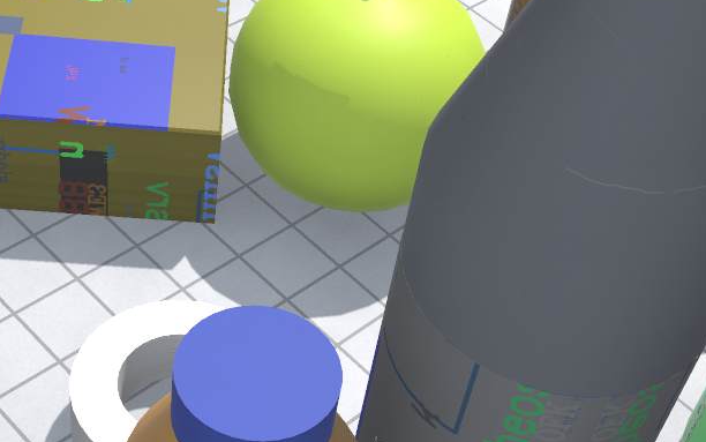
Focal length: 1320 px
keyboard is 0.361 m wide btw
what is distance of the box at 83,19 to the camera Approximately 0.402 m.
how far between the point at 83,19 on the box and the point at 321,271 Approximately 0.106 m.
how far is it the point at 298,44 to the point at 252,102 Approximately 0.023 m.
